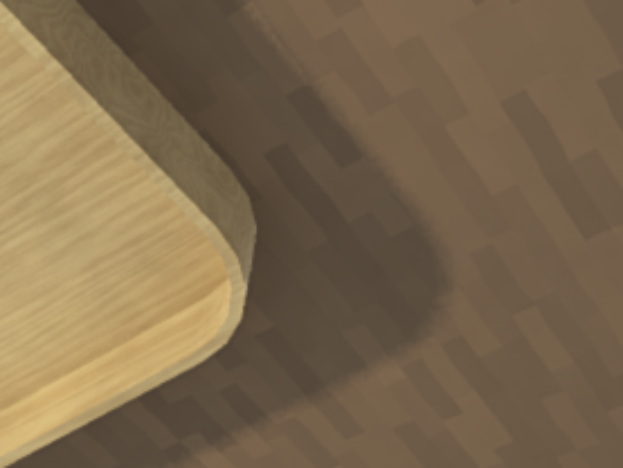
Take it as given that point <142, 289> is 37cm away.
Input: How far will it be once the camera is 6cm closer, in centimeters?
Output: 31
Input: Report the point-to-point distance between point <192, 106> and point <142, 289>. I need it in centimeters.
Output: 6.4
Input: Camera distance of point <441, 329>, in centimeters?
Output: 37.5
